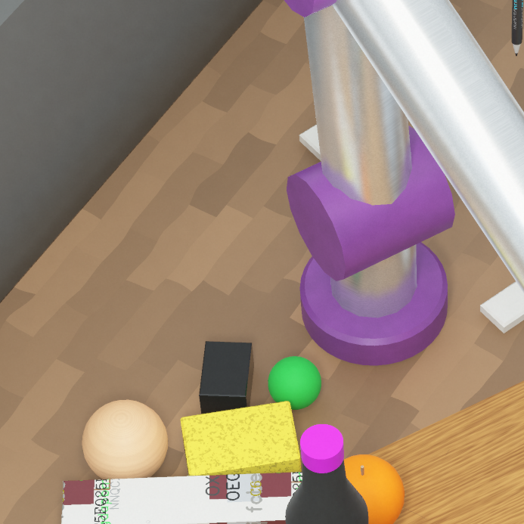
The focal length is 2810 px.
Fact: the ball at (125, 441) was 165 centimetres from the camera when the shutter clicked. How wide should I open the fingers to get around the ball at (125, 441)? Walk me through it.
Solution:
Distance from the camera = 165.0 cm (given)
Edge pixels: (82, 440), (167, 437)
Apparent span = sqrt((167 - 82)**2 + (440 - 437)**2) = 85 px
Physical span = distance from the camera * apparent span / focal length = 165.0 * 85 / 2810 = 5.0 cm
